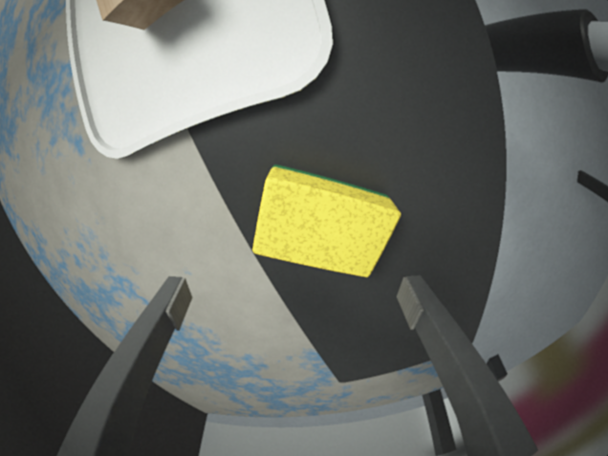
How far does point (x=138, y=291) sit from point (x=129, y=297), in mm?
32

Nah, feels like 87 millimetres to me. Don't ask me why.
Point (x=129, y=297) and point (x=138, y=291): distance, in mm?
32

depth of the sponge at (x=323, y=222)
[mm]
152

